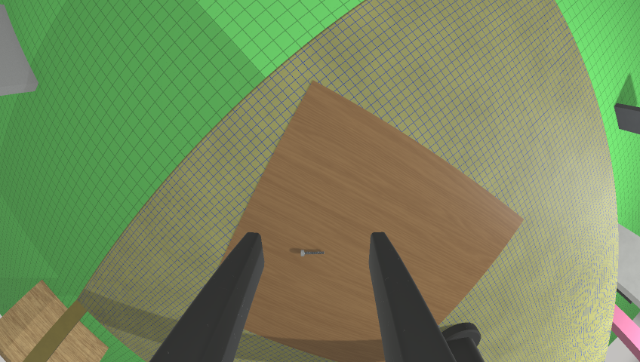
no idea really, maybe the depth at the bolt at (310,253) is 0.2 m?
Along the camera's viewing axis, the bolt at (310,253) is 0.33 m out.
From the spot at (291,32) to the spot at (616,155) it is 2.05 m.
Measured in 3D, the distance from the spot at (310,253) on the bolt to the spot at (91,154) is 1.34 m.
